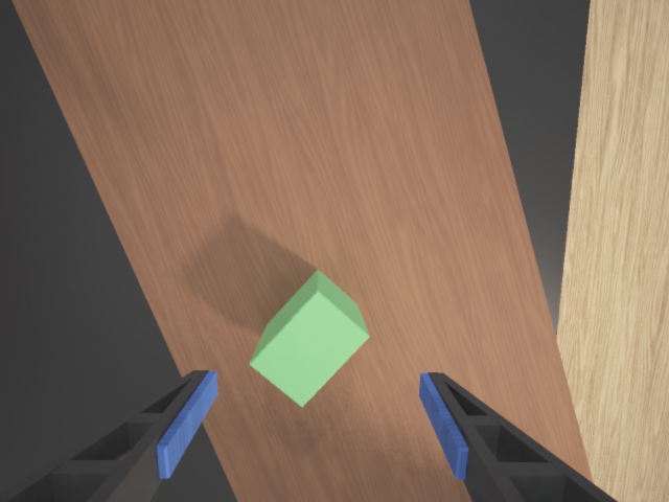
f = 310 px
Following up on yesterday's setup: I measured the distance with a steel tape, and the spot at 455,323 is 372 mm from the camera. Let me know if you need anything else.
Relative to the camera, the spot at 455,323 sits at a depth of 372 mm.
